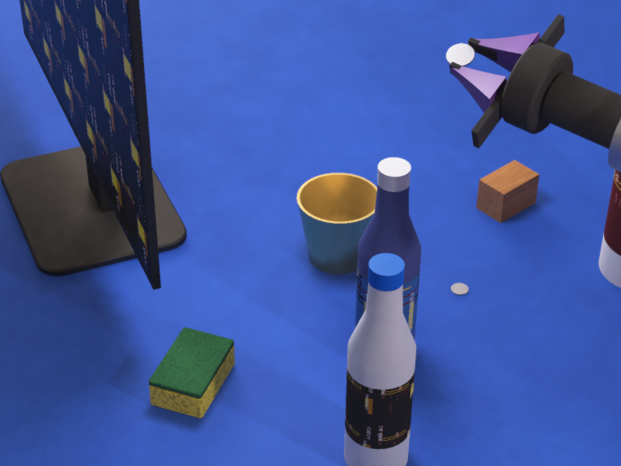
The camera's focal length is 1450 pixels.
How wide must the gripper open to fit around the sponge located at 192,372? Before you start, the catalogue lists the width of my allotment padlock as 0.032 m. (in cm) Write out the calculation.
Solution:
Distance from the camera ≈ 141.0 cm
Opposite edges: (165, 356), (219, 388)
Apparent span = √((219 - 165)² + (388 - 356)²) = 63 px
True span = distance from the camera · apparent span / focal length = 141.0 · 63 / 1450 = 6.1 cm
